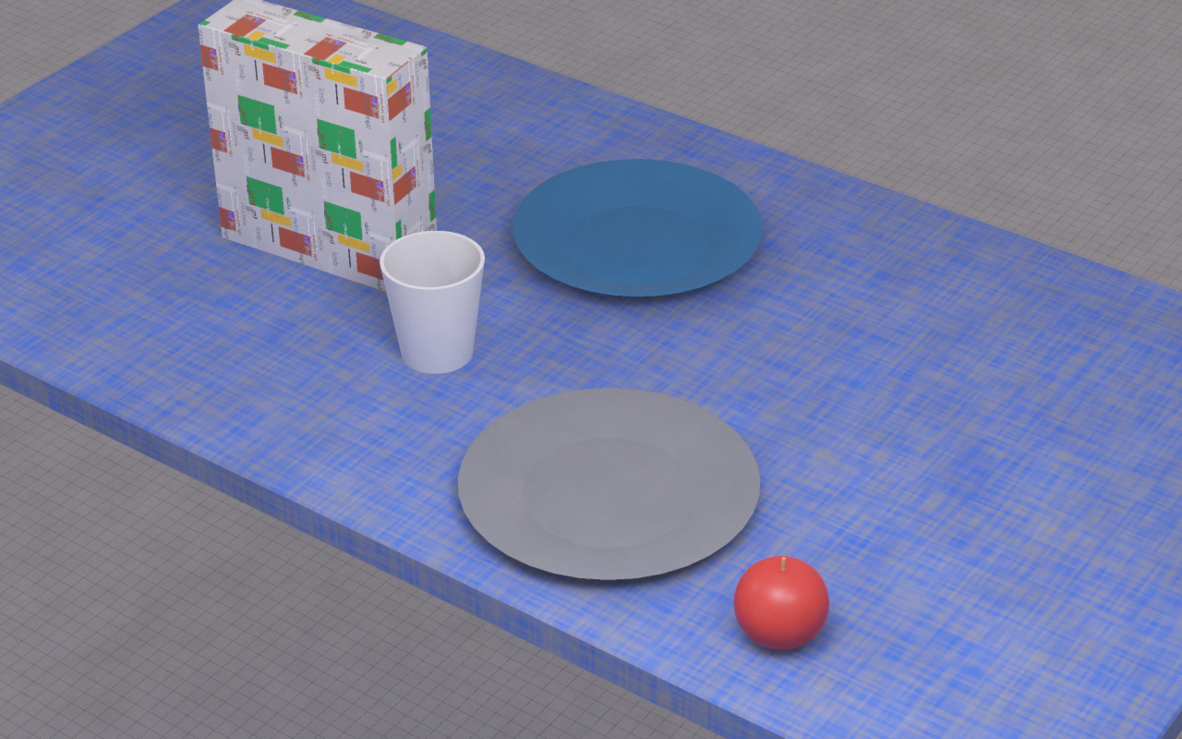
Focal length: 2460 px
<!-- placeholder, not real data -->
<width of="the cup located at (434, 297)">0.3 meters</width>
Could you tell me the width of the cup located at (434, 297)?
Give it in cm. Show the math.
Depth ≈ 187.2 cm
Opposite edges: (388, 296), (477, 307)
Size in the image = √((477 − 388)² + (307 − 296)²) = 90 px
Physical size = depth × size in the image ÷ focal length = 187.2 × 90 ÷ 2460 = 6.8 cm
